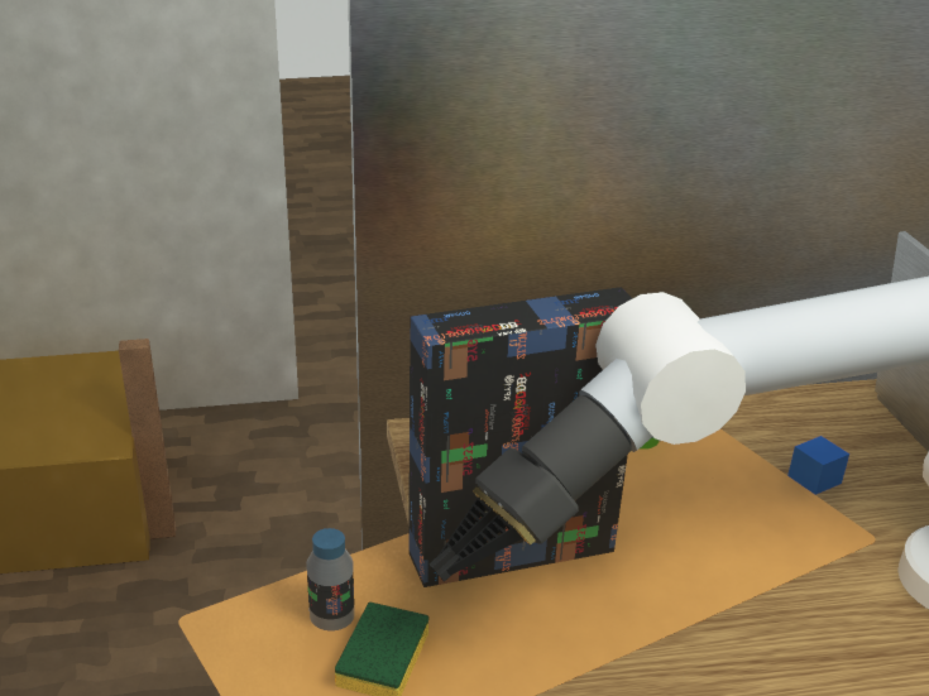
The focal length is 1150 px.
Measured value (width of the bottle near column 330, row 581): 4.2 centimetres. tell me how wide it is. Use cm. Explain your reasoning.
Actual span = 4.2 cm (from the question)
There's nothing to calculate: the width is 4.2 cm.
